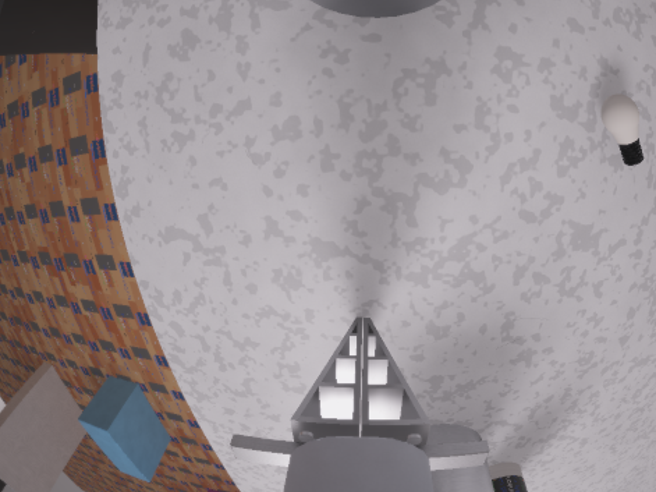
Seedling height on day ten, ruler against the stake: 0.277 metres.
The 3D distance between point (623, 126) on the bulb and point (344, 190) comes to 0.133 metres.
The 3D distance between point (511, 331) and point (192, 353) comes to 0.202 metres.
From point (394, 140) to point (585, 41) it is 0.106 metres.
